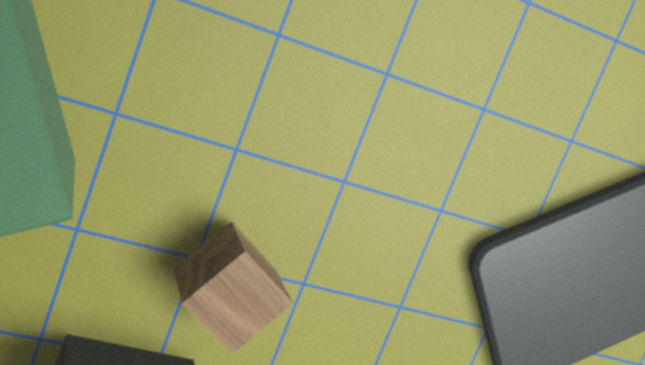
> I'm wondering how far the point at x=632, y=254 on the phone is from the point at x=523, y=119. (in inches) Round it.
3
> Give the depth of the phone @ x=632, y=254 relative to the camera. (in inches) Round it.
13
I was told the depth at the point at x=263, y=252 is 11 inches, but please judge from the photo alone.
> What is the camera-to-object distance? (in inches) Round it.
12
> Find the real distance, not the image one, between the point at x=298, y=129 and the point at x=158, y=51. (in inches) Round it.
2
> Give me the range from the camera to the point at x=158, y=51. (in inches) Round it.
11
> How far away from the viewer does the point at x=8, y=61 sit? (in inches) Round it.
8
